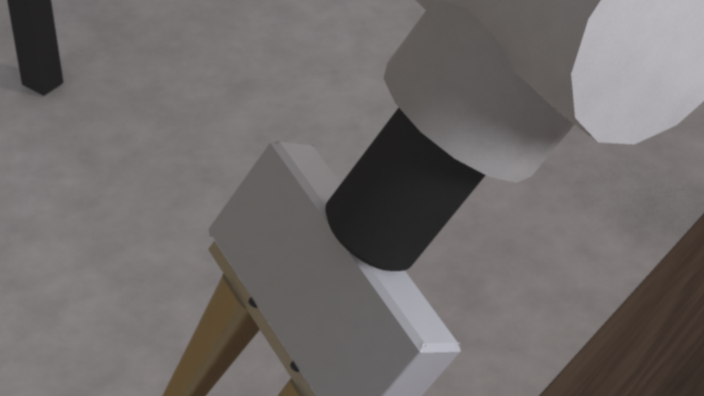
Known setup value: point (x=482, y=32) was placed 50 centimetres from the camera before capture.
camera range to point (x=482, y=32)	50 centimetres
